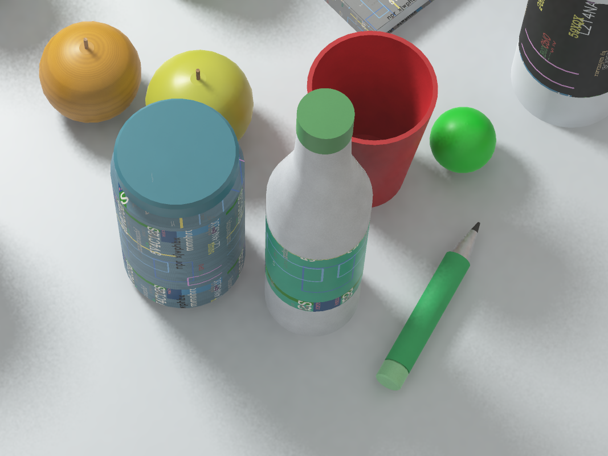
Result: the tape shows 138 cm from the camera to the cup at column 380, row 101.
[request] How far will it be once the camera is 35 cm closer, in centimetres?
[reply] 103 cm
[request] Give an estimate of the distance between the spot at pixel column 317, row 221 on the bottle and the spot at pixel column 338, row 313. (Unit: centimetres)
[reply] 15 cm
